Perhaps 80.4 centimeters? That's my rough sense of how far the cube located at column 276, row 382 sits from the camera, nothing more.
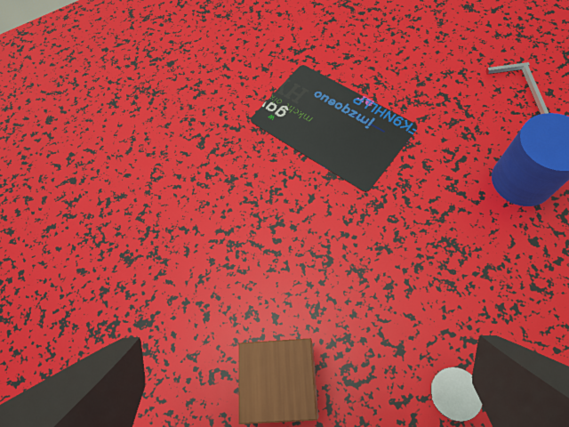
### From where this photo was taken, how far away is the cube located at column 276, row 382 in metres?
0.163 m

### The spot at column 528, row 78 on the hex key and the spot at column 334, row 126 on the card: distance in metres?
0.117 m

